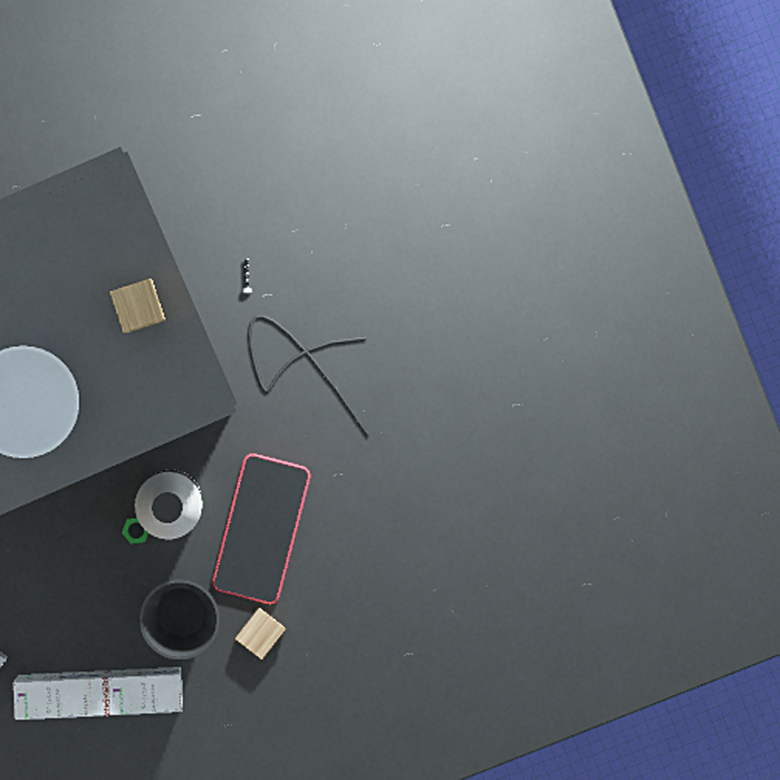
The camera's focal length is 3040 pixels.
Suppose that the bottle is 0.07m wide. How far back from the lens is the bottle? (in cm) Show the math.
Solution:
Actual size: about 7.0 cm (given)
Opposite edges: (145, 529), (194, 480)
Size in pixels = sqrt((194 - 145)^2 + (529 - 480)^2) = 69 px
Distance from the camera = focal length * actual size / size in pixels = 3040 * 7.0 / 69 = 308.4 cm
